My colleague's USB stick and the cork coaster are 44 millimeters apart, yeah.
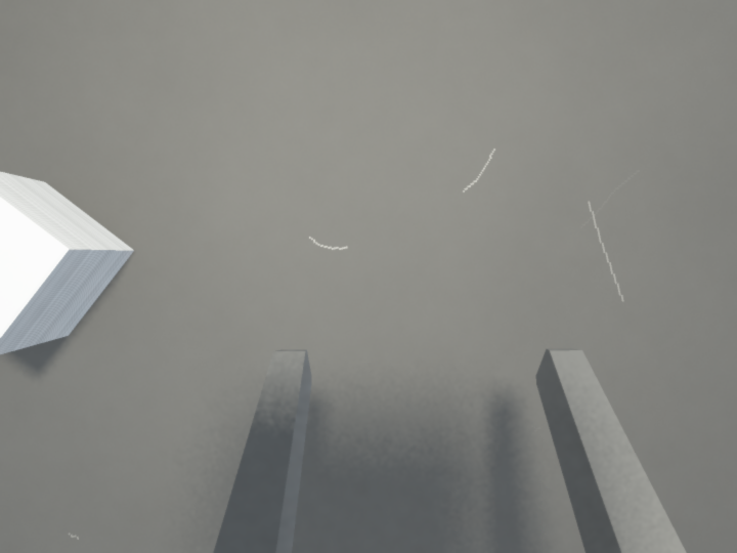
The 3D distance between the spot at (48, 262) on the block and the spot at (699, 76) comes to 232 millimeters.
